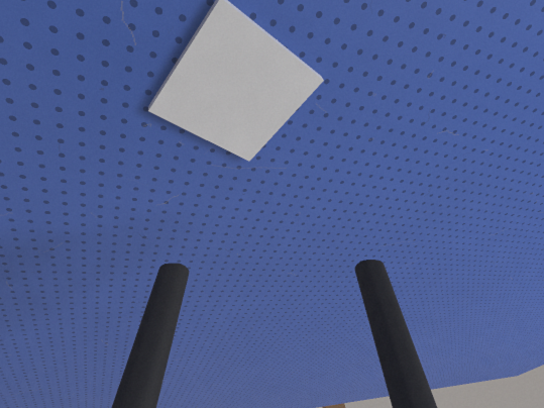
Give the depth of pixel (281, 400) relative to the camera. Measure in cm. Along the camera's viewing axis, pixel (281, 400) is 62.3 cm out.
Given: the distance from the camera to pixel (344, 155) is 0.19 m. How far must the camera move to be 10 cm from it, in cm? That would be 9 cm.
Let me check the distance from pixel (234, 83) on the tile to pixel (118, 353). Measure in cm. Going straight from pixel (234, 83) on the tile to pixel (118, 353) covers 29.7 cm.
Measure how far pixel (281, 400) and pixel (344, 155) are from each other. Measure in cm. Taking depth into account, pixel (281, 400) and pixel (344, 155) are 56 cm apart.
